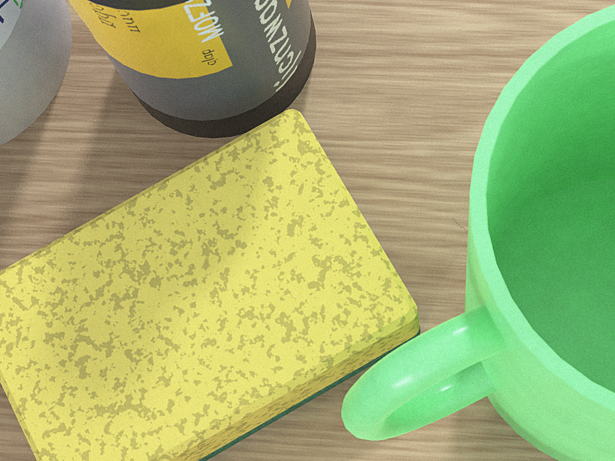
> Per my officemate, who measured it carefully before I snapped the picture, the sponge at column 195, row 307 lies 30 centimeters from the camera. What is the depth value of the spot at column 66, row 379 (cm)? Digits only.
29.9
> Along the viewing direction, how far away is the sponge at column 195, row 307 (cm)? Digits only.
30
